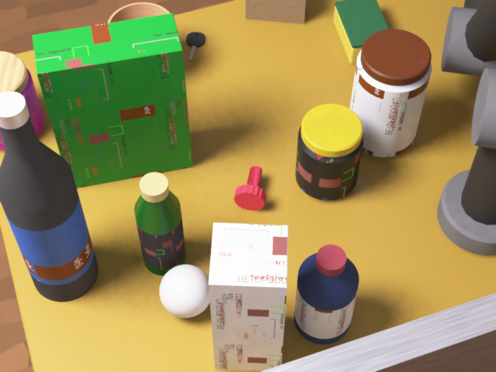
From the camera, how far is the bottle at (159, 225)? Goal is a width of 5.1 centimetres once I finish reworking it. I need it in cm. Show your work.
True size: about 4.9 cm
Edge pixels: (137, 227), (182, 219)
Apparent size = sqrt((182 - 137)^2 + (227 - 219)^2) = 46 px
Focal length: about 870 px
Depth = focal length * true size / apparent size = 870 * 4.9 / 46 = 92.7 cm
